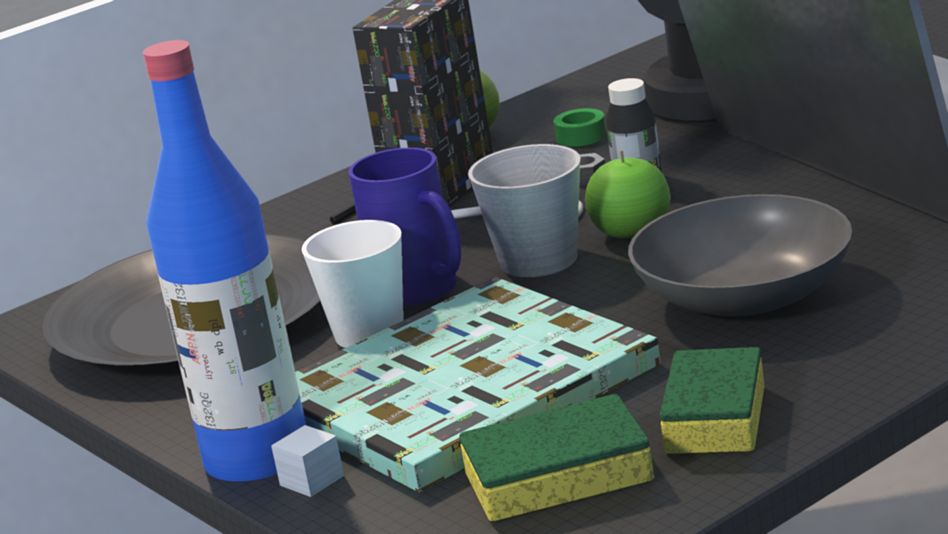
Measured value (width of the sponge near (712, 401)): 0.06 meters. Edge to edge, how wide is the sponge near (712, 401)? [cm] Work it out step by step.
Real size ≈ 6.0 cm (as stated)
No estimate is needed, so the answer is 6.0 cm.
